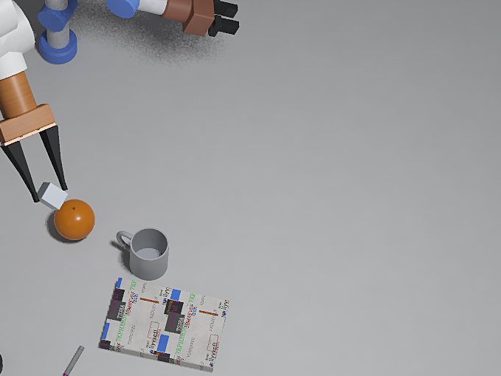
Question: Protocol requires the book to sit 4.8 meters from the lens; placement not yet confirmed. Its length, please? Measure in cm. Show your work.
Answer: Depth ≈ 423.4 cm
Opposite edges: (109, 312), (221, 336)
Apparent span = √((221 - 109)² + (336 - 312)²) = 115 px
Focal length ≈ 2270 px
Physical span = depth × apparent span / focal length = 423.4 × 115 / 2270 = 21.4 cm
